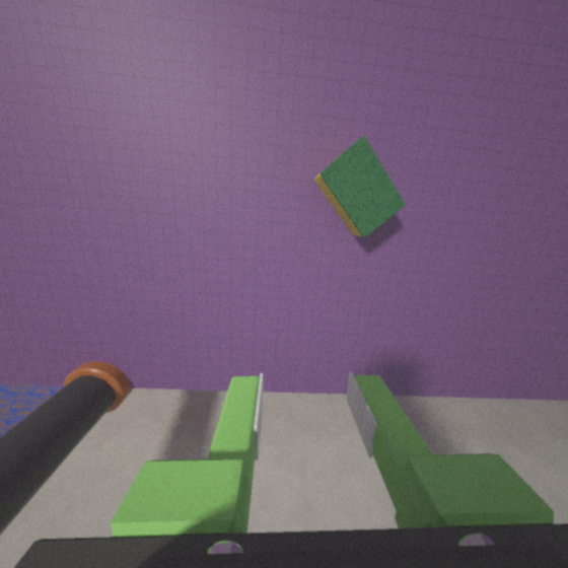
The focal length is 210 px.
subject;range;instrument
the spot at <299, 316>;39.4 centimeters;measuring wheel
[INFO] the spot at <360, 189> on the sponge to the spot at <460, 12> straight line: 26 centimeters
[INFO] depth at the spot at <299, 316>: 39.4 centimeters
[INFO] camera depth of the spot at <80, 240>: 34 centimeters
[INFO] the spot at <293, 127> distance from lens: 30.7 centimeters
